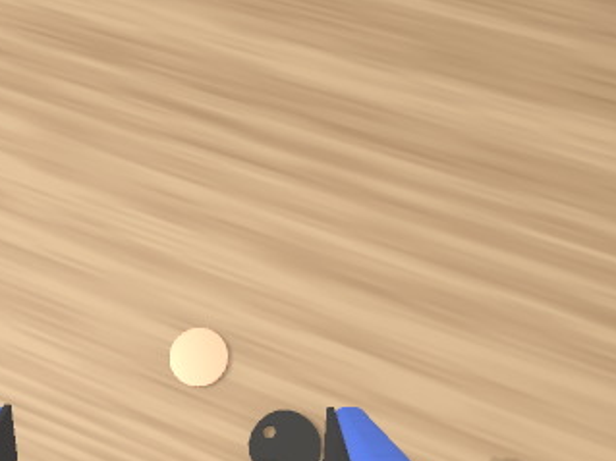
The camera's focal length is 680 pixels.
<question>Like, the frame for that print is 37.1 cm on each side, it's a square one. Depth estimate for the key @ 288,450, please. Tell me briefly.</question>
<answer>It's about 20.6 cm away.</answer>
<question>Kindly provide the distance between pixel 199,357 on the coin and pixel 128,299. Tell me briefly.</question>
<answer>Somewhere around 3.3 cm.</answer>
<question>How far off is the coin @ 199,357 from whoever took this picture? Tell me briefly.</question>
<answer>It's 21.7 cm away.</answer>
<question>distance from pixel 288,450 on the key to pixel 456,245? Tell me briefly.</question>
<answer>Just about 8.6 cm.</answer>
